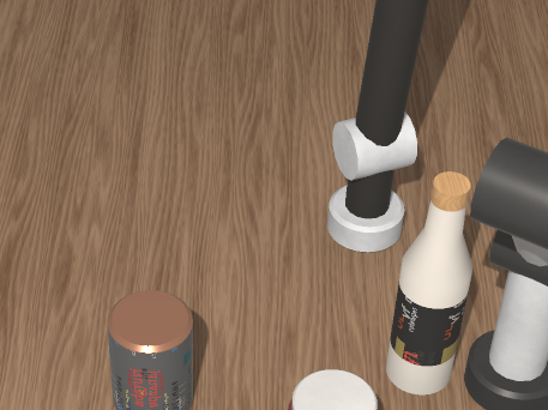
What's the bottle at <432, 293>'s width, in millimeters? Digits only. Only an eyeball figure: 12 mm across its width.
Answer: 59
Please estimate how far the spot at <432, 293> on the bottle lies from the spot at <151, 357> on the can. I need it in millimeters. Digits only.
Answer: 244
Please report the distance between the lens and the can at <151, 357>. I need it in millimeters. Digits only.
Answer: 1136
